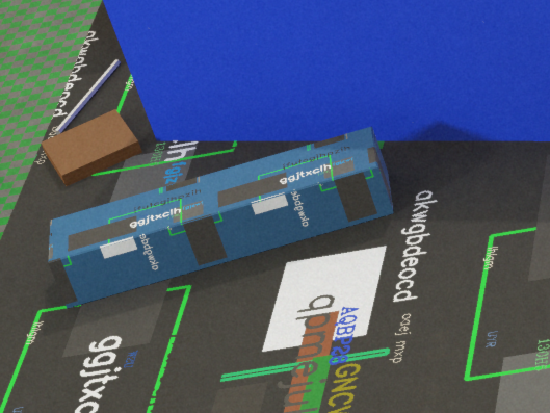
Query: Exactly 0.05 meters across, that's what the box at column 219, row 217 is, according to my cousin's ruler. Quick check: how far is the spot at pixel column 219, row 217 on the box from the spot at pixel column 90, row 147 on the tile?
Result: 0.17 meters
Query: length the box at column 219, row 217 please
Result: 0.18 meters
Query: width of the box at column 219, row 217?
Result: 0.05 meters
